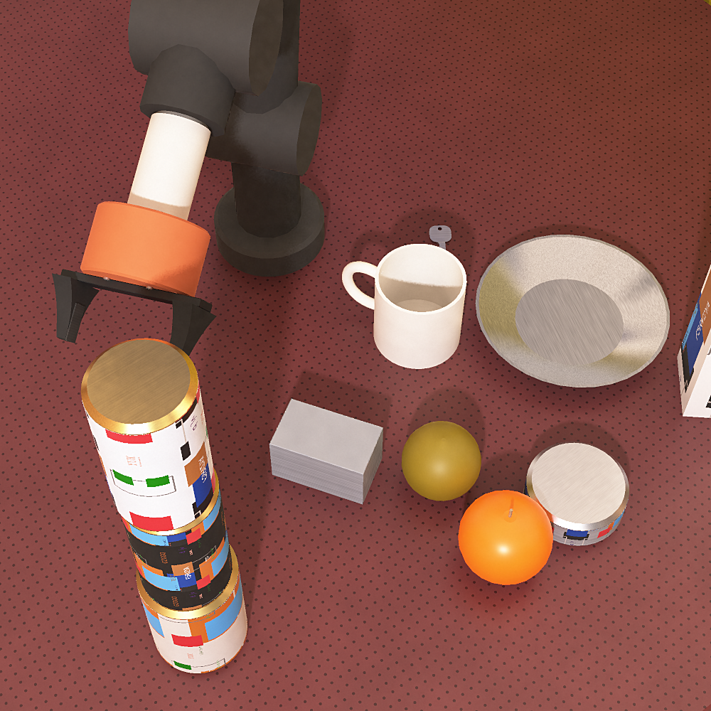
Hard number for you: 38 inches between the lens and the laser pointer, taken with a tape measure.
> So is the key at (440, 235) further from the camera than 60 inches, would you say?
No
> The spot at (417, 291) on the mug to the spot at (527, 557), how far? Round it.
Around 12 inches.
